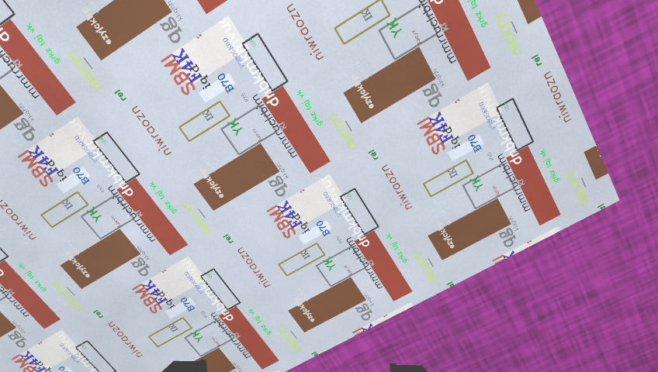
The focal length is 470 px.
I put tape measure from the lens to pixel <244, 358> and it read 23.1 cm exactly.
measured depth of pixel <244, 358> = 23.1 cm
